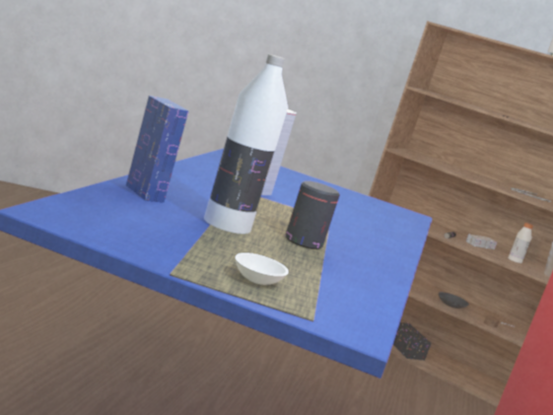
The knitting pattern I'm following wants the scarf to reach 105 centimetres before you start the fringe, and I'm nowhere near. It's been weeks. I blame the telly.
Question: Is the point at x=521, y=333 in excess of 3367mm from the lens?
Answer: no

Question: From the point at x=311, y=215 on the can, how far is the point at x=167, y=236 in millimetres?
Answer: approx. 282mm

